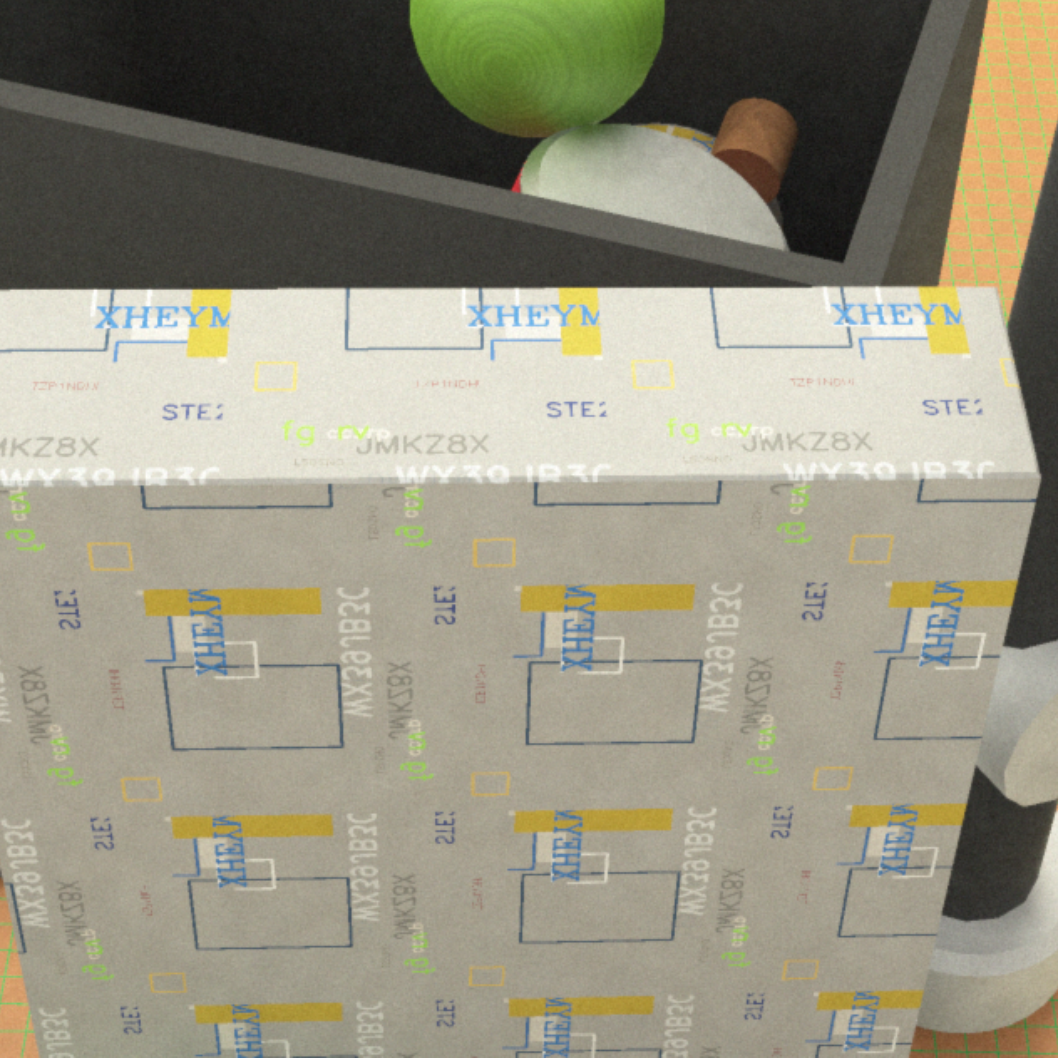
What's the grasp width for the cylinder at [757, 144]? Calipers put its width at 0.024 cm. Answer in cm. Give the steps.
0.024 cm can't be right, so I'll go by the picture.
Distance ~ 82.8 cm
Endpoints: (718, 132), (788, 160)
Size in pixels = sqrt((788 - 718)**2 + (160 - 132)**2) = 75 px
Focal length ~ 2650 px
Actual size = distance * size in pixels / focal length = 82.8 * 75 / 2650 = 2.3 cm
